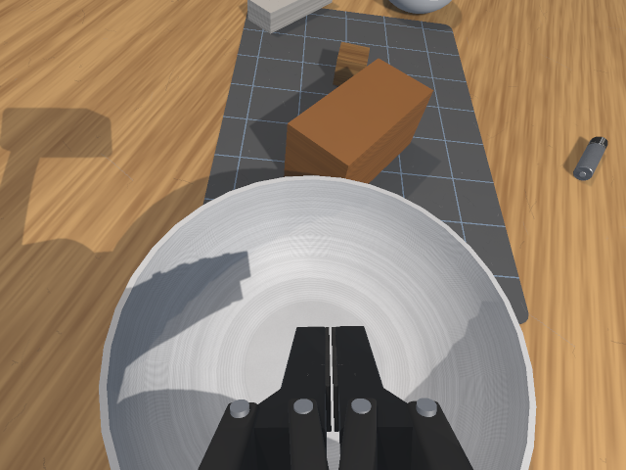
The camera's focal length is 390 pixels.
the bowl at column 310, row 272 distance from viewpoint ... 251 millimeters.
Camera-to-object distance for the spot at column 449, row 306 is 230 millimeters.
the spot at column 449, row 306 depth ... 230 millimeters.
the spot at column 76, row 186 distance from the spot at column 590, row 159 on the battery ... 417 millimeters.
